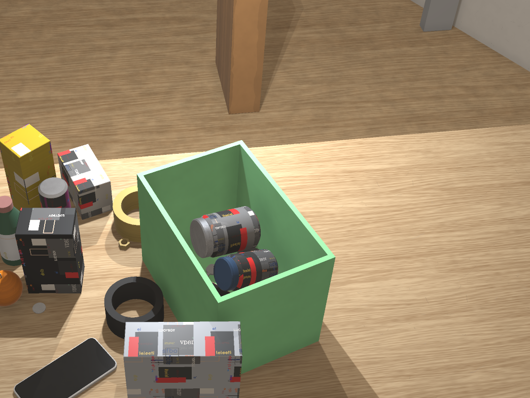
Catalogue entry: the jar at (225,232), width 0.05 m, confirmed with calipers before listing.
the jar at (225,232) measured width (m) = 0.05
